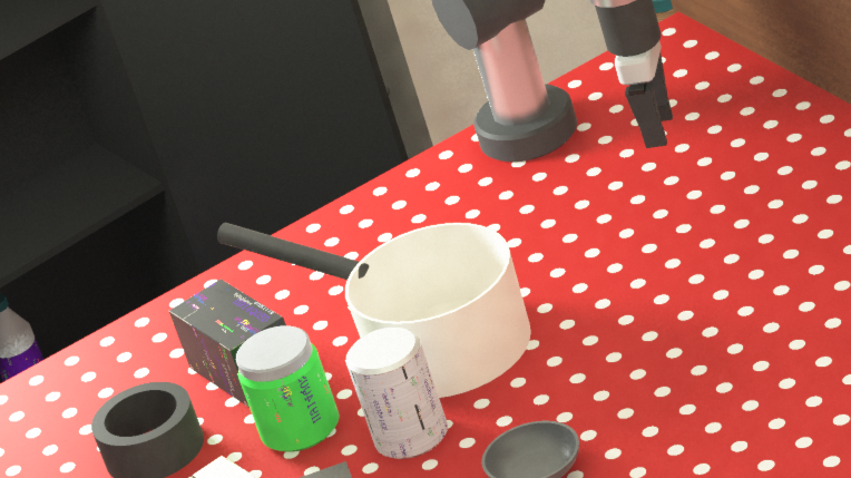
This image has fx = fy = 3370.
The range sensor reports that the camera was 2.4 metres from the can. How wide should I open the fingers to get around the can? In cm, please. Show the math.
Depth = 240.0 cm (from the question)
Opposite edges: (361, 405), (432, 381)
Size in pixels = √((432 − 361)² + (405 − 381)²) = 75 px
True size = depth × size in pixels / focal length = 240.0 × 75 / 3370 = 5.3 cm
